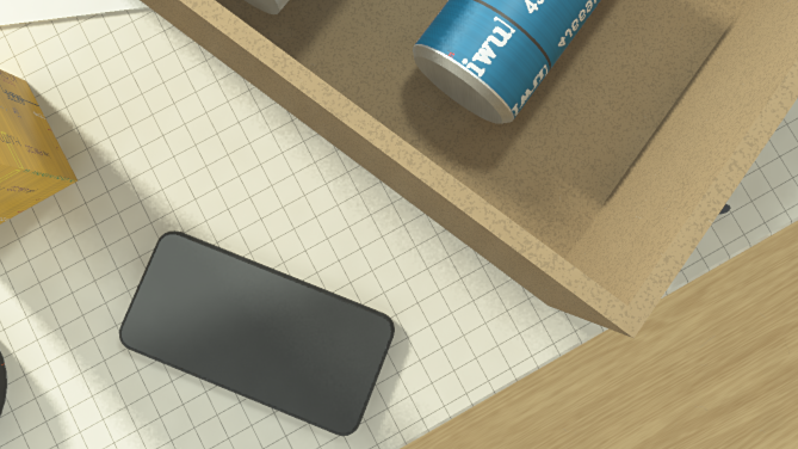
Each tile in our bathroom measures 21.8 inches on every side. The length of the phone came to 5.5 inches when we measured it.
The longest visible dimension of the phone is 5.5 inches.
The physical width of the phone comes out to 2.6 inches.
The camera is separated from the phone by 17.2 inches.
